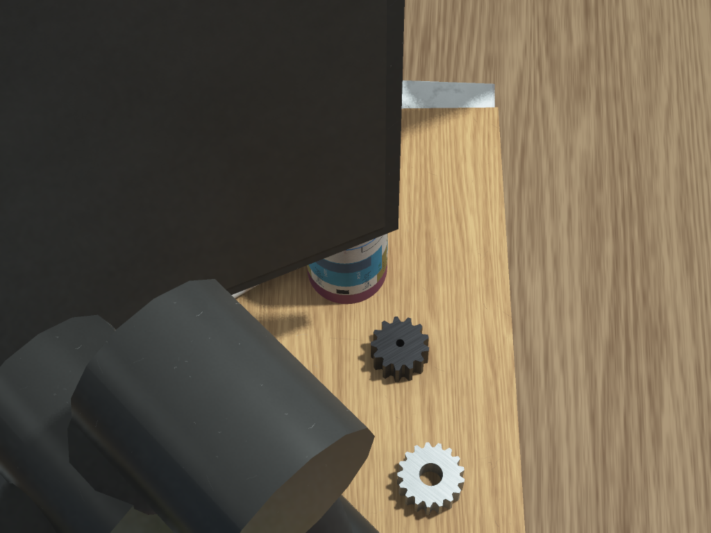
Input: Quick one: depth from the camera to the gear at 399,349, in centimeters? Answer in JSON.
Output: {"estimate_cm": 84.9}
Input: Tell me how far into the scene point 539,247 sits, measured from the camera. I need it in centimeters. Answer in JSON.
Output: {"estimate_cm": 158.3}
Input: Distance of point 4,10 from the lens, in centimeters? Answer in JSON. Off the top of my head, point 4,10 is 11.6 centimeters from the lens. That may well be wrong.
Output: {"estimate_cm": 47.5}
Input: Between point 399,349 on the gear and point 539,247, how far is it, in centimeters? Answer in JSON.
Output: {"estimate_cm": 76.4}
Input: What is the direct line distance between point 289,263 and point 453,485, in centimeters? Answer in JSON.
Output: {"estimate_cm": 18.4}
